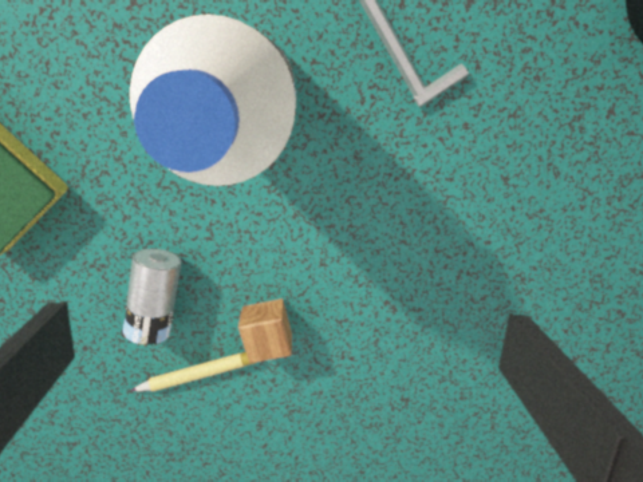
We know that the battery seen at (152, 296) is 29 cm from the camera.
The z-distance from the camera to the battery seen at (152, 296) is 29 cm.
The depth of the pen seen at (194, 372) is 34 cm.
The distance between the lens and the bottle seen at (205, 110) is 13 cm.
